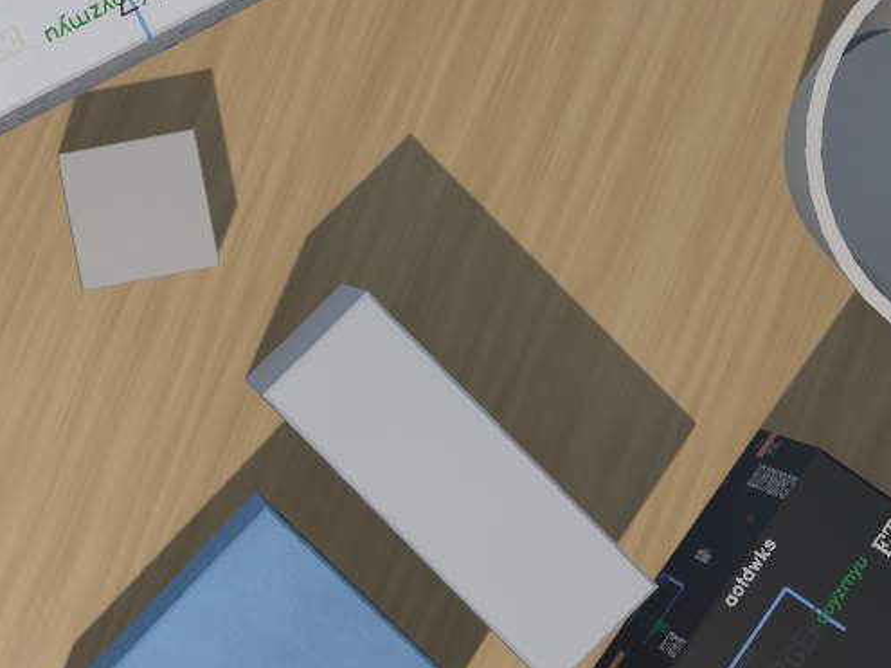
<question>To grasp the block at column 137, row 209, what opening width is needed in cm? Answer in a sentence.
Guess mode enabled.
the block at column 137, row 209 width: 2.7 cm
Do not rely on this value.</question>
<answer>It measures about 2.9 cm.</answer>
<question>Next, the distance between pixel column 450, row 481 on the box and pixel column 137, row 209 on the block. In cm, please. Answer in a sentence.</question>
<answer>The distance is about 9.3 cm.</answer>
